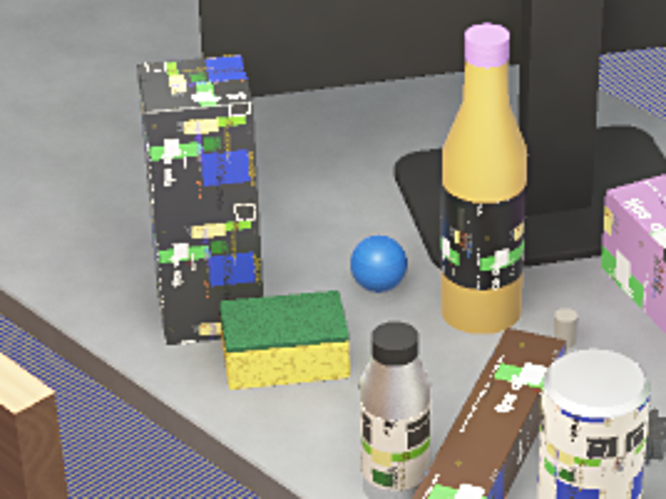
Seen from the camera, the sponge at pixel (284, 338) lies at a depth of 143cm.
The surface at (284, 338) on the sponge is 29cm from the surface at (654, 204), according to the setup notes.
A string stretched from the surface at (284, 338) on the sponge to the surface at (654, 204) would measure 29cm.
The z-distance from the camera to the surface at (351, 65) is 150cm.
